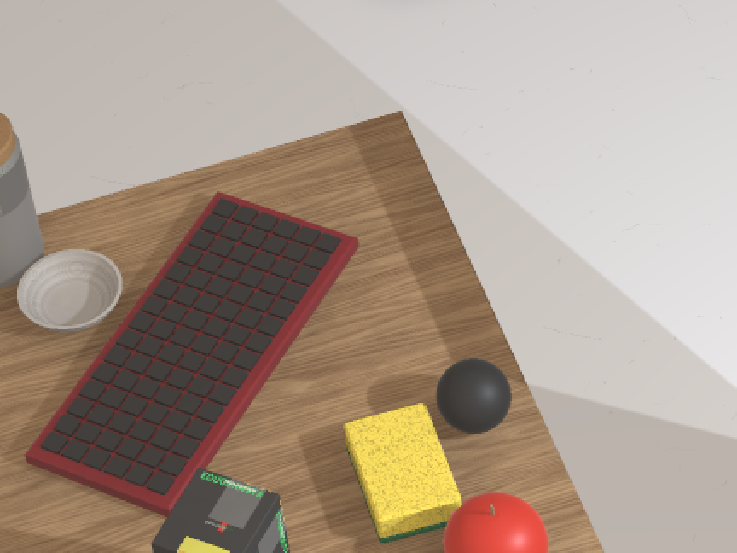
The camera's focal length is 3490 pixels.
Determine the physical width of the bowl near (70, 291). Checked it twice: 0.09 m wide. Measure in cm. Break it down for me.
True size = 9.0 cm (as stated)
So the width is 9.0 cm.
